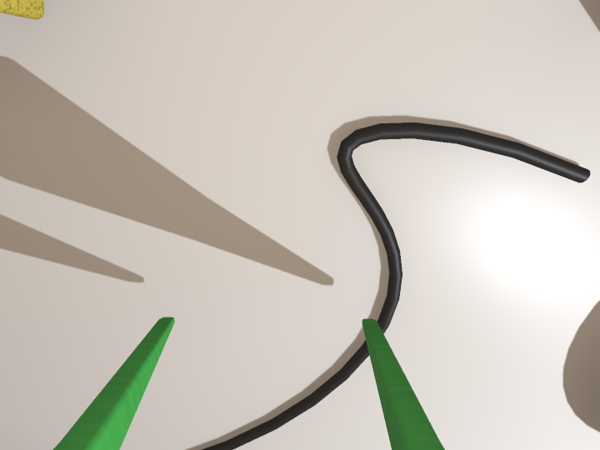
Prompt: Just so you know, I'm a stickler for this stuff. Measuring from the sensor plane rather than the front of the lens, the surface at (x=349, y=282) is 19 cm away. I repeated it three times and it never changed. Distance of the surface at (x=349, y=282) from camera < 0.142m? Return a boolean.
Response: false

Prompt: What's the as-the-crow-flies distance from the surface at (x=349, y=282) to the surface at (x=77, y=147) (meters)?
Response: It comes to 0.152m.

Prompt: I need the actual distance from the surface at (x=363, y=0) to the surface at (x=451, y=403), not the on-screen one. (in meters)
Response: Straight line: 0.246m.

